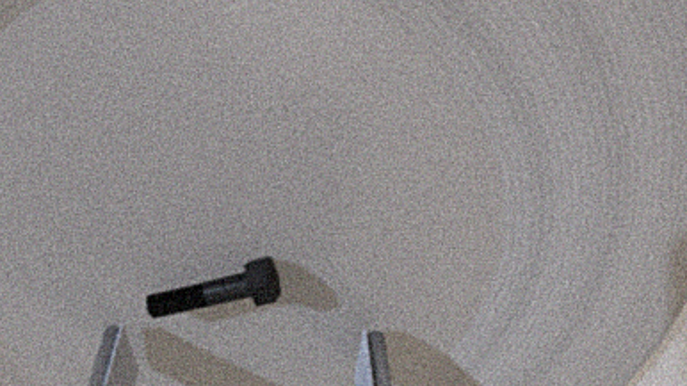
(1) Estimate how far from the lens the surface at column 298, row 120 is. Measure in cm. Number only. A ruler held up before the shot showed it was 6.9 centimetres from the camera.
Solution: 6.9
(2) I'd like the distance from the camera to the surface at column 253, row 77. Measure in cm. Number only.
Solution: 6.5
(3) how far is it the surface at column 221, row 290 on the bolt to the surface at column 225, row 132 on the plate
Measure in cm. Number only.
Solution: 2.6
